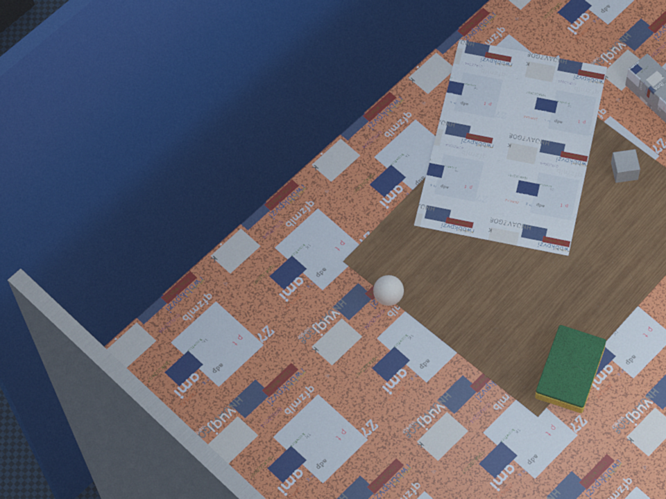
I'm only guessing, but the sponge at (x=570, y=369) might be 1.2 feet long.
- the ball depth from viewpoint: 8.8 feet.
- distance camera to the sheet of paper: 9.2 feet.
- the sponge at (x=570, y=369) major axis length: 0.3 feet.
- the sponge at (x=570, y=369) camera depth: 8.7 feet.
